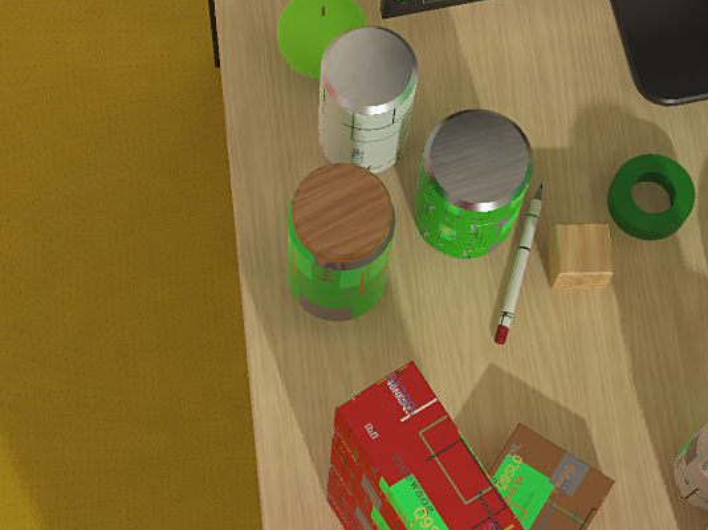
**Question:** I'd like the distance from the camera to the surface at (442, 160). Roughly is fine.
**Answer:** 113 cm.

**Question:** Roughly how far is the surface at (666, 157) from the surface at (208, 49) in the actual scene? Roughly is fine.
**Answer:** 109 cm.

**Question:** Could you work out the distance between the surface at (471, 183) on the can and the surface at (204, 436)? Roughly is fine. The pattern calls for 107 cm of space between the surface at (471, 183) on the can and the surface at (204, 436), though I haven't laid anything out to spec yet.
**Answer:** 100 cm.

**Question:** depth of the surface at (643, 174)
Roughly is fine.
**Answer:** 124 cm.

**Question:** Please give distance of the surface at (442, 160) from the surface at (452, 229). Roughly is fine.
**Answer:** 6 cm.

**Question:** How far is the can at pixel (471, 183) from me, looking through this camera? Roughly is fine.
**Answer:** 113 cm.

